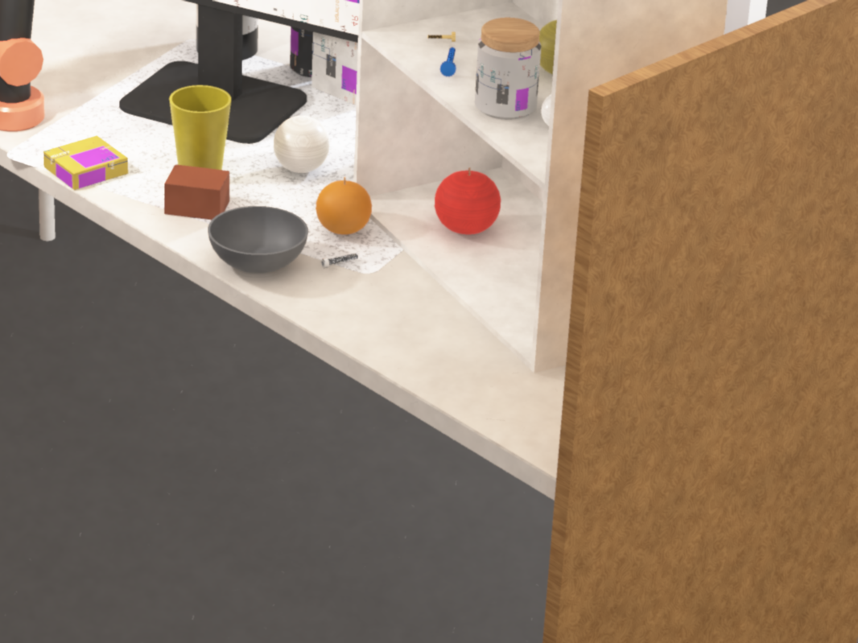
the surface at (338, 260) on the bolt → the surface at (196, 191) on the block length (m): 0.21
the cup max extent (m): 0.11
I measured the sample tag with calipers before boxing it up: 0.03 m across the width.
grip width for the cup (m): 0.07
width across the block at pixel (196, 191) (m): 0.08
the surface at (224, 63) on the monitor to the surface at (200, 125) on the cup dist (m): 0.24
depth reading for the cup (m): 3.44
